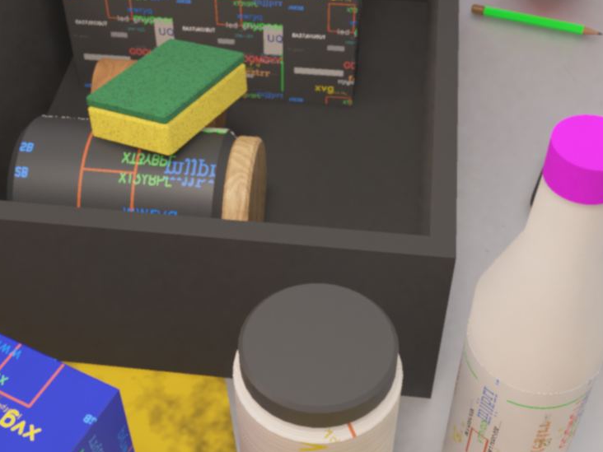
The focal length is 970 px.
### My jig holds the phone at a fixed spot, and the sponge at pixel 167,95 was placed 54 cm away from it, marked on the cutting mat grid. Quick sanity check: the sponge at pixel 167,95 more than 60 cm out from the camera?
Nope.

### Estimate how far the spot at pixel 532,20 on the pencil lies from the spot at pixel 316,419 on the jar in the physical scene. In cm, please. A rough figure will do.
50 cm.

